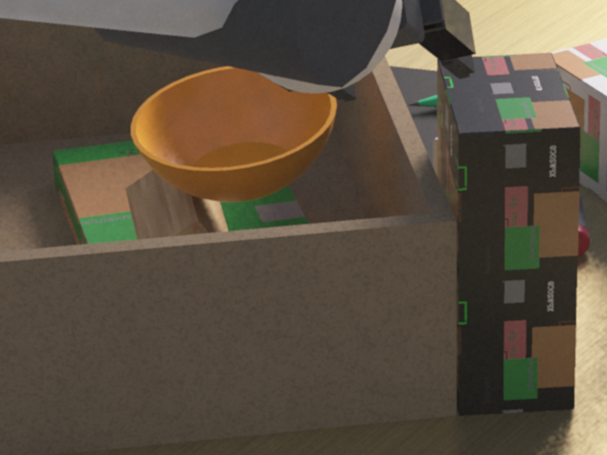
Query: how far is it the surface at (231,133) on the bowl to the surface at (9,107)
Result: roughly 0.8 ft
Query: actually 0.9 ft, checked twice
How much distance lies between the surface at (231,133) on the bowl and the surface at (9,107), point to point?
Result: 0.9 ft
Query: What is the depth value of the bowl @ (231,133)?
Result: roughly 5.8 ft
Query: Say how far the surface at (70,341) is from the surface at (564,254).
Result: roughly 1 ft
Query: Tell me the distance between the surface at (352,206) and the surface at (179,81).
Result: roughly 0.6 ft
